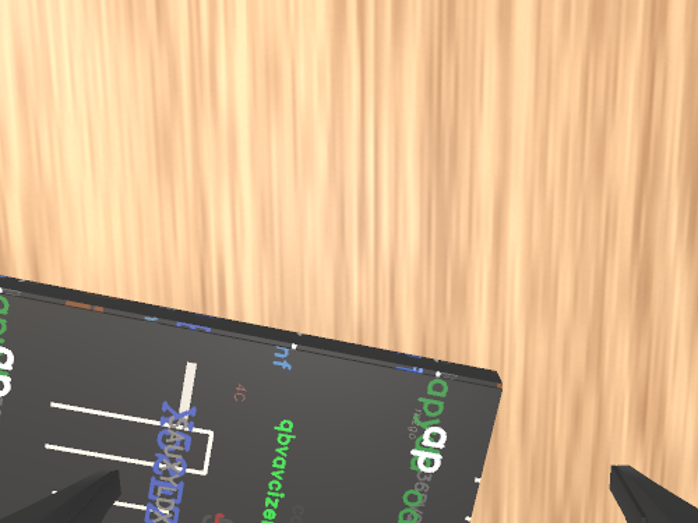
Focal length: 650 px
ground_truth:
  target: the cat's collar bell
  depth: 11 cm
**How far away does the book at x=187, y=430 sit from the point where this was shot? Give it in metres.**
0.152 m

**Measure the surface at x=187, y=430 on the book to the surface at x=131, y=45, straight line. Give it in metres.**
0.087 m

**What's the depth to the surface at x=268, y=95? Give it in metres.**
0.149 m

